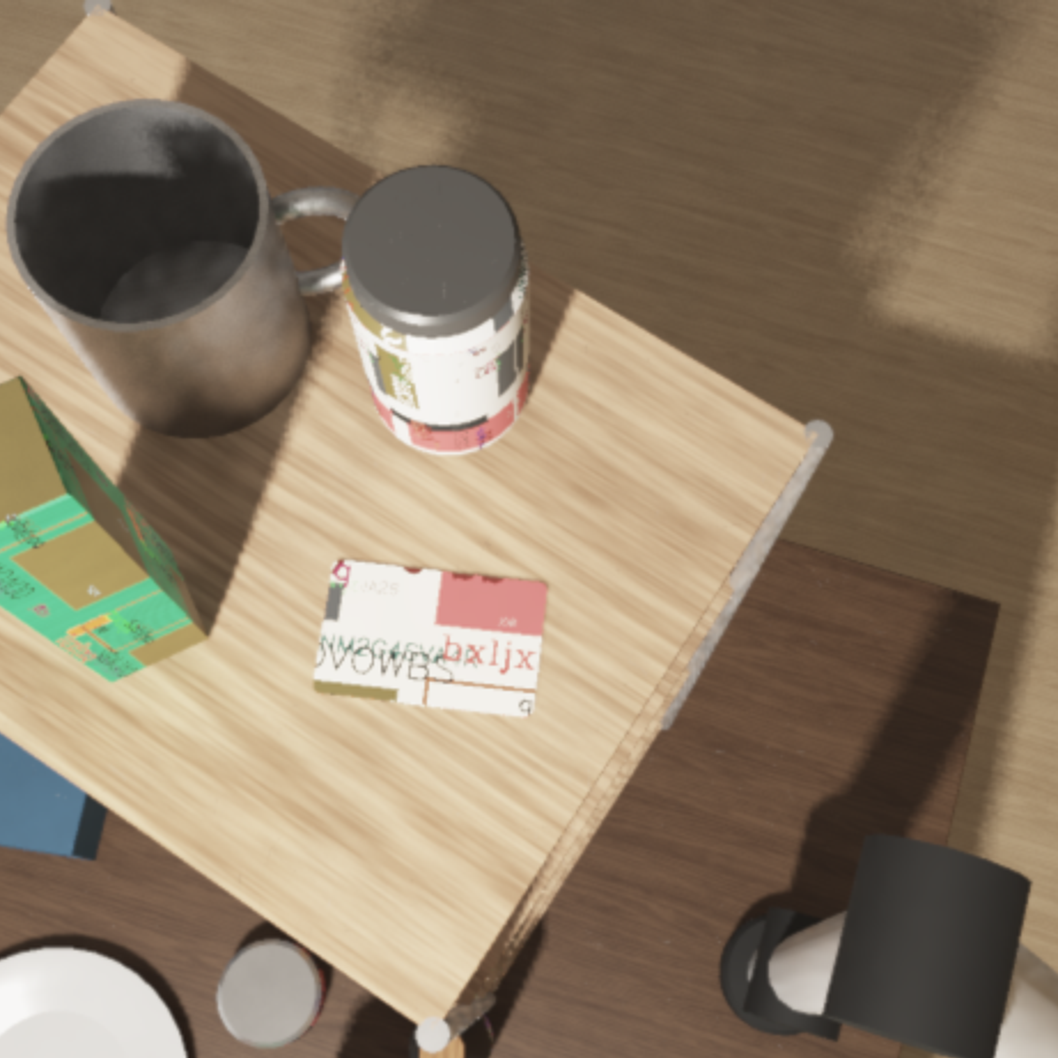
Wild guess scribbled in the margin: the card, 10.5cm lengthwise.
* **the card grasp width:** 5.2cm
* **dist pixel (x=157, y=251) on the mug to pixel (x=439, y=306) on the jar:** 19.3cm
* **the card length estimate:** 8.5cm
